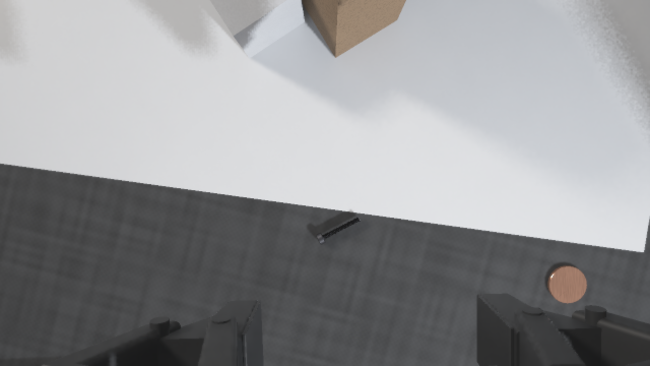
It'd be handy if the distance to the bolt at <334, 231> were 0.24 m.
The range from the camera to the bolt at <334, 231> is 0.22 m.
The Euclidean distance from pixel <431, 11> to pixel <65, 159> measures 0.19 m.
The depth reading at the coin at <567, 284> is 0.22 m.
